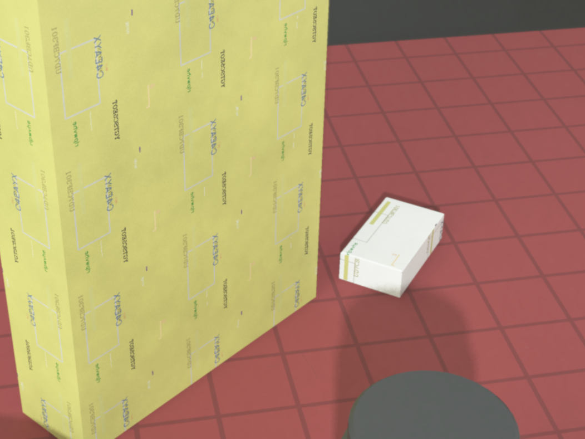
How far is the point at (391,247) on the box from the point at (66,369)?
0.255m.

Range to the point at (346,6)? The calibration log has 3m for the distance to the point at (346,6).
3m.

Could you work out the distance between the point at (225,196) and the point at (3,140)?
0.135m.

